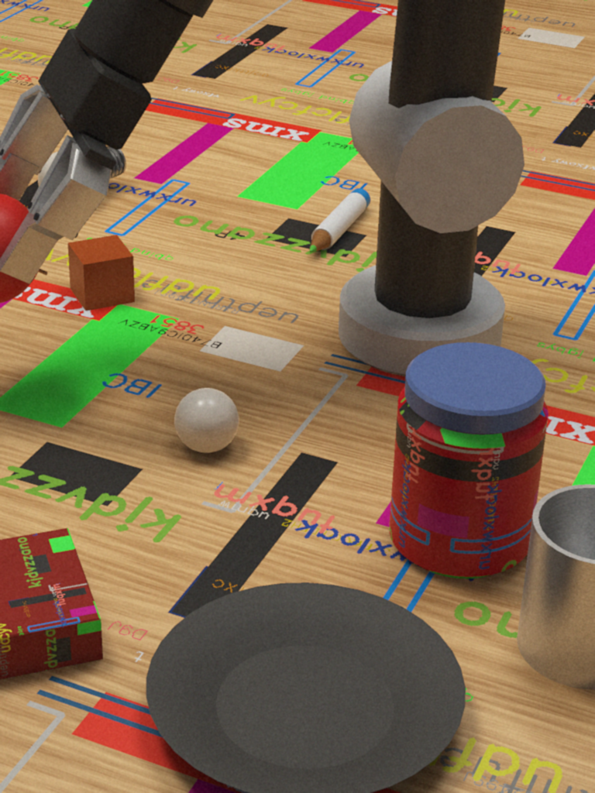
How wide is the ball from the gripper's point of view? 3.9 centimeters
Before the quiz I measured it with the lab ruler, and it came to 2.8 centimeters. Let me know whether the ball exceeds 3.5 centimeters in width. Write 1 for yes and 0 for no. 0
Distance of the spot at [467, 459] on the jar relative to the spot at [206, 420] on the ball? 13.8 centimeters
